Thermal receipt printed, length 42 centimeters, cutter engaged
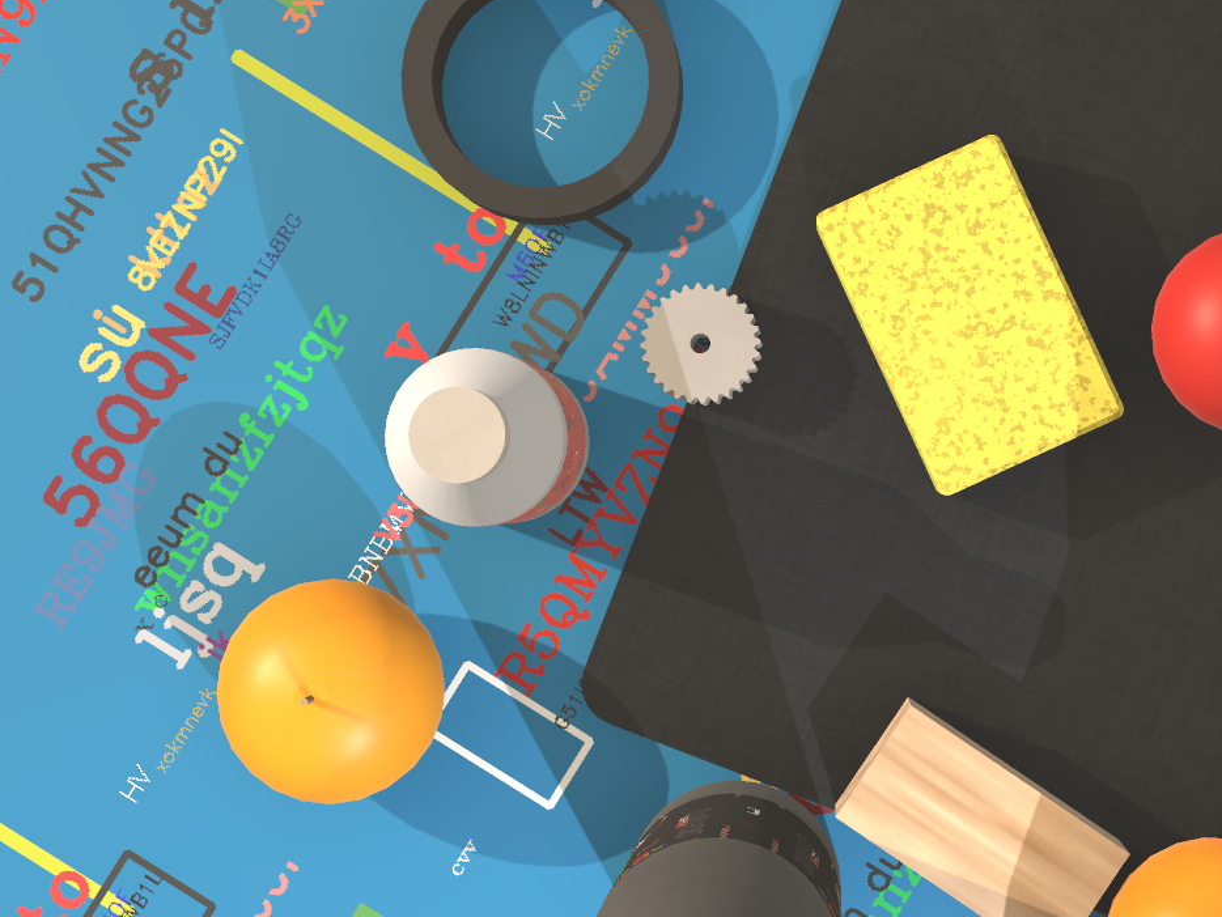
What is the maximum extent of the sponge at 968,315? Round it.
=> 11 centimeters
